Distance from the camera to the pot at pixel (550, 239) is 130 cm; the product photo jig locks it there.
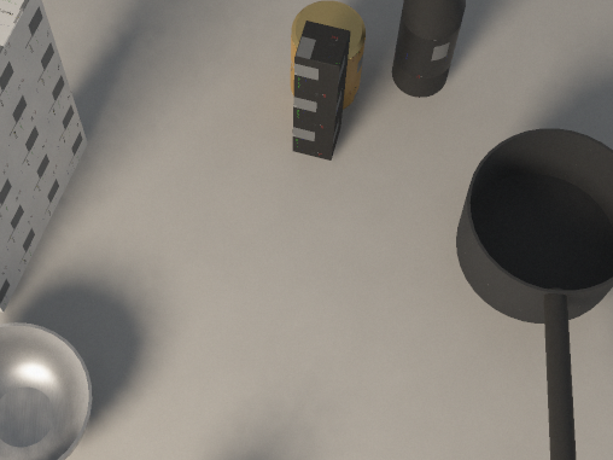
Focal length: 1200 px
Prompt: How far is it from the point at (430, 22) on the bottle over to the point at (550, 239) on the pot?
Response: Around 27 cm.

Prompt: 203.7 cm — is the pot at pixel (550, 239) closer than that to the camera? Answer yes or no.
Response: Yes.

